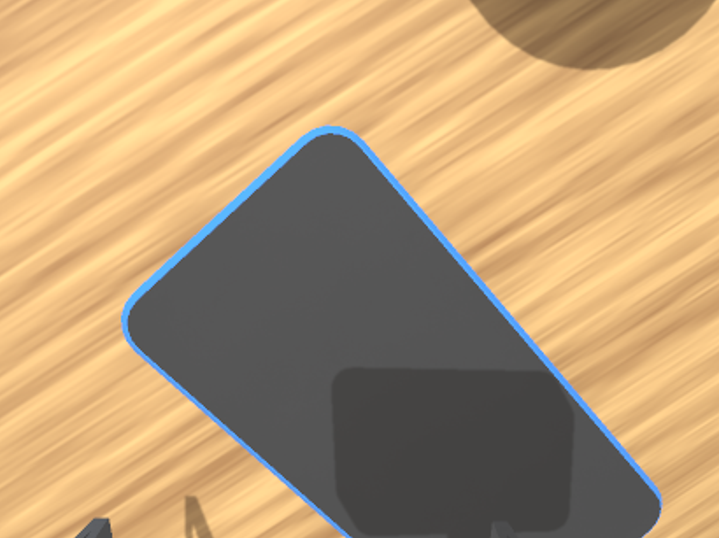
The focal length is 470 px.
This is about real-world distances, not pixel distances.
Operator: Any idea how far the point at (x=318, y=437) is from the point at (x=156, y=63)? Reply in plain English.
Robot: In the real scene, the point at (x=318, y=437) and the point at (x=156, y=63) are separated by 102mm, point to point.
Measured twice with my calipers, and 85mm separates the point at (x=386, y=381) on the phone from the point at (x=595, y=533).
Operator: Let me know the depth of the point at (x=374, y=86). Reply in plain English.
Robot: The range from the camera to the point at (x=374, y=86) is 120mm.
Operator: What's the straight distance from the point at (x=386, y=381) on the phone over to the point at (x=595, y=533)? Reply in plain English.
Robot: Measured in 3D, the distance from the point at (x=386, y=381) on the phone to the point at (x=595, y=533) is 85mm.
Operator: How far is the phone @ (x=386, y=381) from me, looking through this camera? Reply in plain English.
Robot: The phone @ (x=386, y=381) sits 126mm from the camera.
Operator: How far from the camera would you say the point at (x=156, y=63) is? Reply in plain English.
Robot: The point at (x=156, y=63) has a depth from the camera of 111mm.
